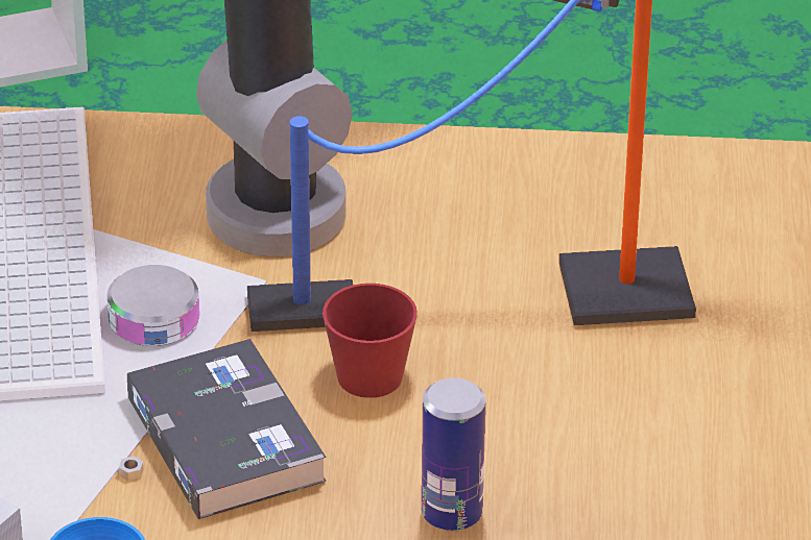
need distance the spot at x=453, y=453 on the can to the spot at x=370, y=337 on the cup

Straight line: 0.26 m.

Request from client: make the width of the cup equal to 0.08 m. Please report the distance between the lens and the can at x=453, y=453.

Roughly 2.6 m.

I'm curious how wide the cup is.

Close to 0.07 m.

